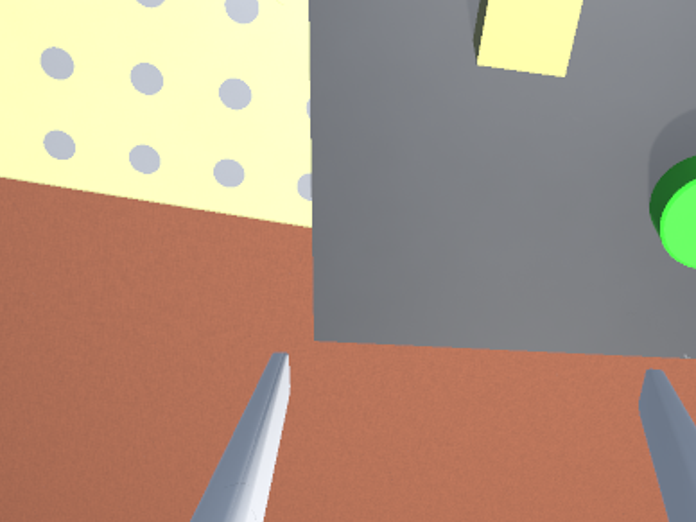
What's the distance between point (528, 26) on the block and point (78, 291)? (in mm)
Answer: ~1009 mm
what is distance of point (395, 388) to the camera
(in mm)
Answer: ~1236 mm
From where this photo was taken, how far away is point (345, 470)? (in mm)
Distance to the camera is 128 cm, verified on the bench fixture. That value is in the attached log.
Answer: 1280 mm
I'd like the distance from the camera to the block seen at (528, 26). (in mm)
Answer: ~282 mm
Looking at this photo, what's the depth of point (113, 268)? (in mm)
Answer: ~1131 mm
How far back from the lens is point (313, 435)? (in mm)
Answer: ~1249 mm
